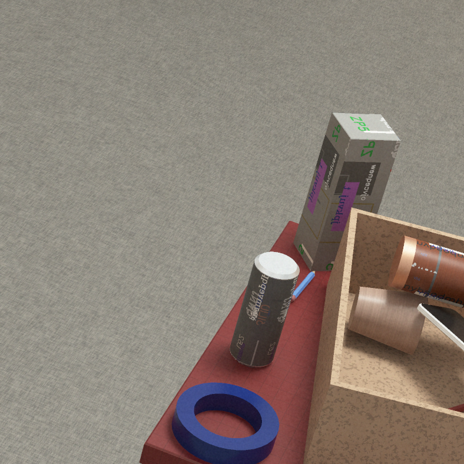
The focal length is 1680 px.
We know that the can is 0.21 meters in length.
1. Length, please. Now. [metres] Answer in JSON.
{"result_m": 0.21}
